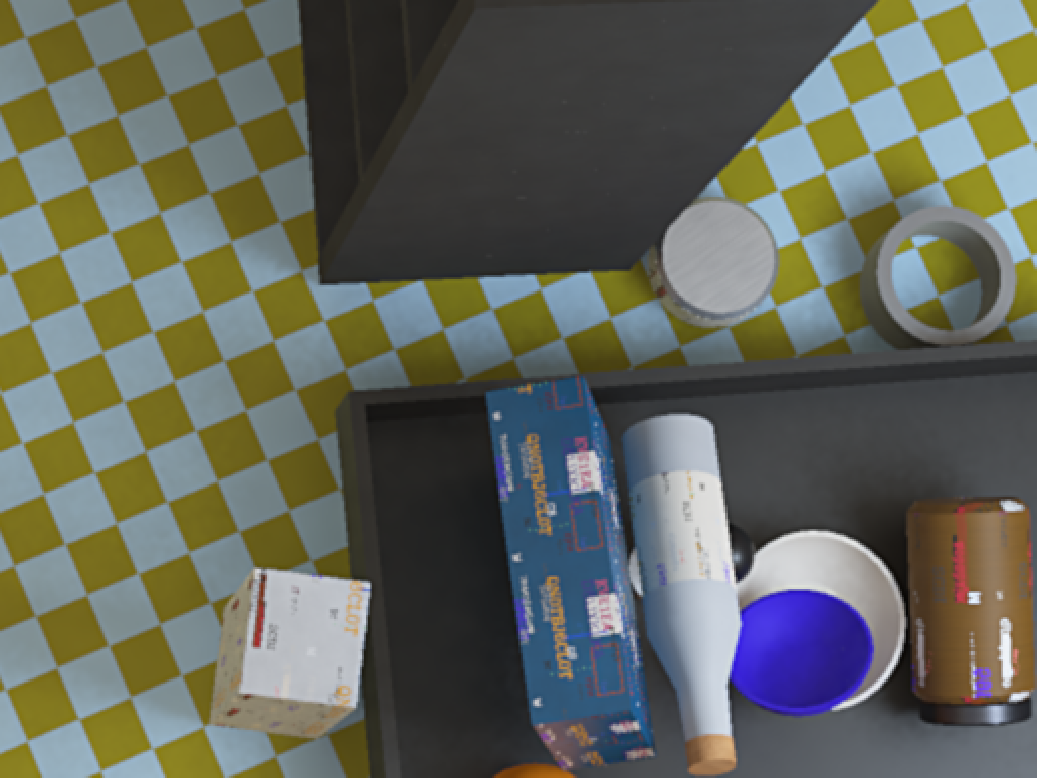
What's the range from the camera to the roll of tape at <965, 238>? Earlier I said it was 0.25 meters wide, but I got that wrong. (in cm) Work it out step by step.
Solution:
Real size ~ 10.3 cm
Endpoints: (861, 278), (1013, 278)
Size in the image = 1013 - 861 = 152 px
Focal length ~ 3920 px
Distance from the camera = focal length * real size / size in the image = 3920 * 10.3 / 152 = 265.6 cm
